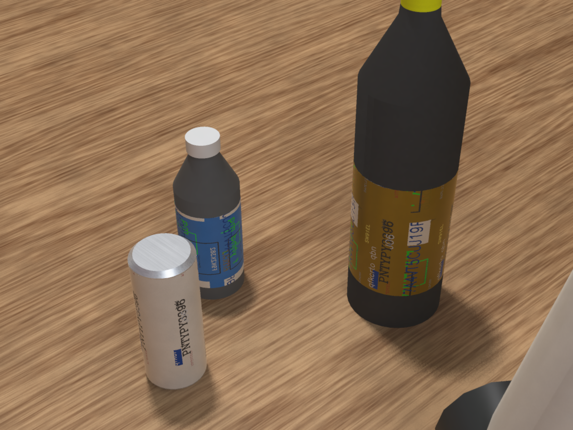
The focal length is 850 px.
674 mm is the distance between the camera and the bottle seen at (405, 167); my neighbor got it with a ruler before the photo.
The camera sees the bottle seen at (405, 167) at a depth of 674 mm.
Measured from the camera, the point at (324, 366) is 748 mm away.
